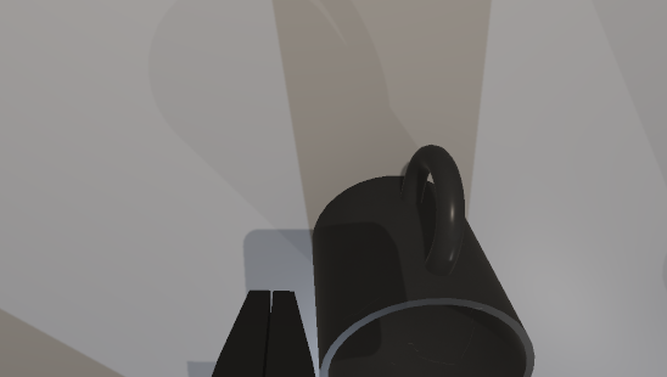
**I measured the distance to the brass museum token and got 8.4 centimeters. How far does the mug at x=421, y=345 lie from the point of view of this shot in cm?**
25.7 centimeters.

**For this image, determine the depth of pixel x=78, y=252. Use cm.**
25.9 centimeters.

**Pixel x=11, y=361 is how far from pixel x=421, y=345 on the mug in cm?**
25.8 centimeters.

